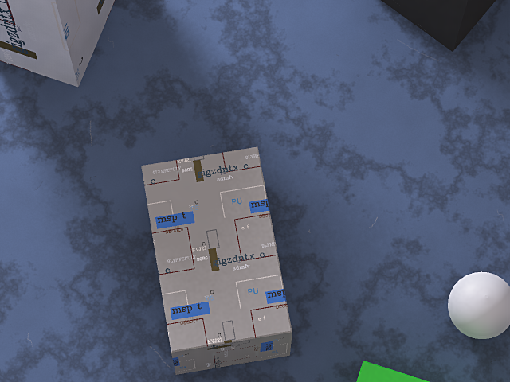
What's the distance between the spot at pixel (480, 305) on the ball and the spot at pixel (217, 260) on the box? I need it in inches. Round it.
Approx. 7 in.
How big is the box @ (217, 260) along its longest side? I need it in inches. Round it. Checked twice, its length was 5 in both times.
5 in.
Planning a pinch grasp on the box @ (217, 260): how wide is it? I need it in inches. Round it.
Approx. 3 in.
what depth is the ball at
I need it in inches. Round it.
Approx. 37 in.
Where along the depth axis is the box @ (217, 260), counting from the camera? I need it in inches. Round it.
Approx. 37 in.
